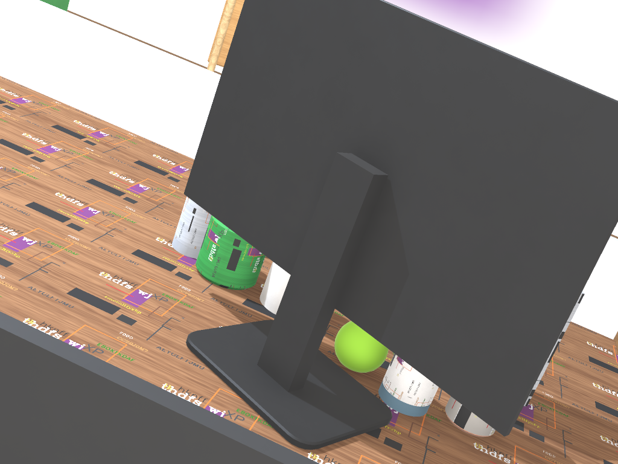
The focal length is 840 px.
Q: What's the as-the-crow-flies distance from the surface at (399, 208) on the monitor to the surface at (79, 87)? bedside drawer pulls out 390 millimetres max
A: 1061 millimetres
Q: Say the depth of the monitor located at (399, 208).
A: 870 millimetres
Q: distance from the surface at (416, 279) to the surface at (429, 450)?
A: 224 millimetres
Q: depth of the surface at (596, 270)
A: 1553 millimetres
